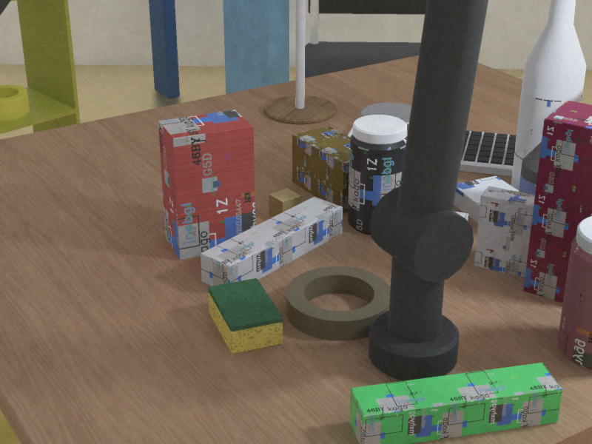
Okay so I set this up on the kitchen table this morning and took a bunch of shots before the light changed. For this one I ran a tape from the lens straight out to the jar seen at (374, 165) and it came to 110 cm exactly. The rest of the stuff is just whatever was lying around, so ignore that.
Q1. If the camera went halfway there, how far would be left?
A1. 55 cm.

